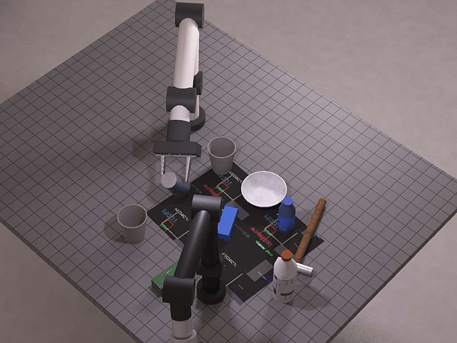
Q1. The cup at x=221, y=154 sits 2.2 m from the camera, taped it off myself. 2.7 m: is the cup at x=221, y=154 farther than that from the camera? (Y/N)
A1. N

